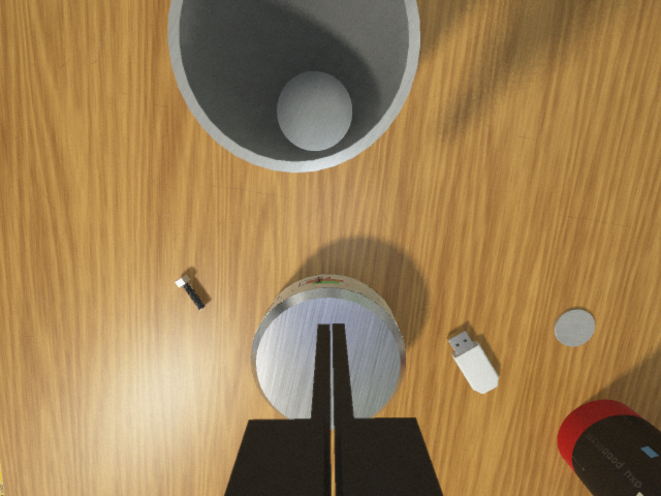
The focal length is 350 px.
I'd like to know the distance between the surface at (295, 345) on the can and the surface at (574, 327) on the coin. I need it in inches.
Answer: About 6.8 inches, straight-line.
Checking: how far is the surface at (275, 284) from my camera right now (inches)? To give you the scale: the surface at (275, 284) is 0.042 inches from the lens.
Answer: I think there's been a mix-up: it looks like 8.4 inches, not 0.042 inches.
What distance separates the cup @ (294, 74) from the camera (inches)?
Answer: About 7.3 inches.
